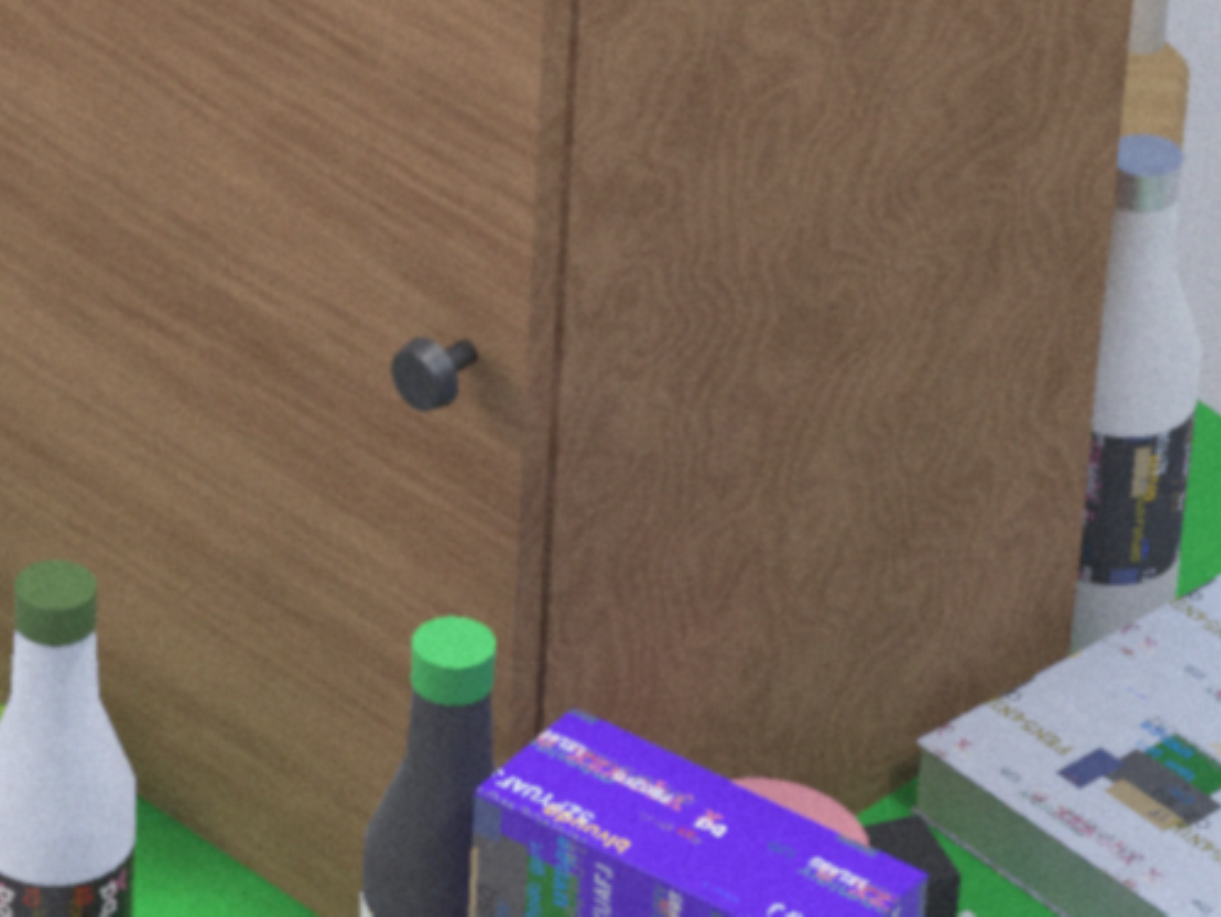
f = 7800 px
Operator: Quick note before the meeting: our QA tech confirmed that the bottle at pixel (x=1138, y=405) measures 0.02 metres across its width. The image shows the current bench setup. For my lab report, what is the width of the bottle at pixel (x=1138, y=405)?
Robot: 0.02 metres
